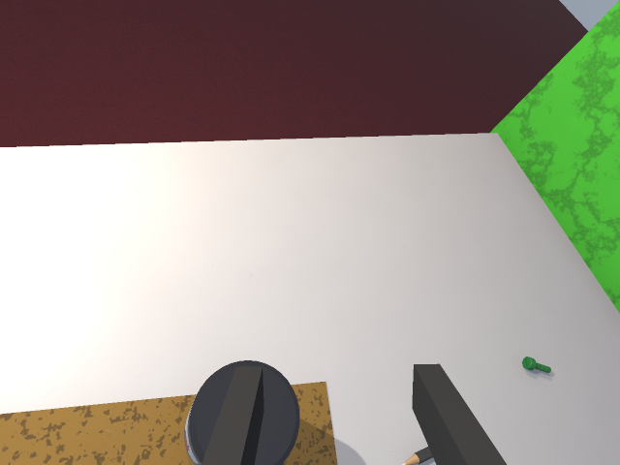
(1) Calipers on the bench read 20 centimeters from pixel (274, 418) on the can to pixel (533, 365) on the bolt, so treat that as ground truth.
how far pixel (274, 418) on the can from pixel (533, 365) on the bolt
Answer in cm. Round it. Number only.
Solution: 20
